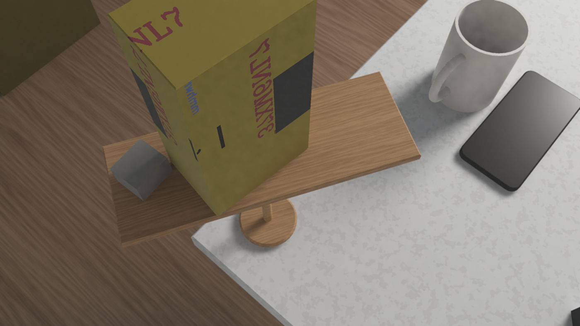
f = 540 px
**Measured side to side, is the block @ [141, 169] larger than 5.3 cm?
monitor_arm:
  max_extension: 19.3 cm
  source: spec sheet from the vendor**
no

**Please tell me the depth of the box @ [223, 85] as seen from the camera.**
29.2 cm

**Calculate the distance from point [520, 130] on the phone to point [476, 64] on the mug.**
11.3 cm

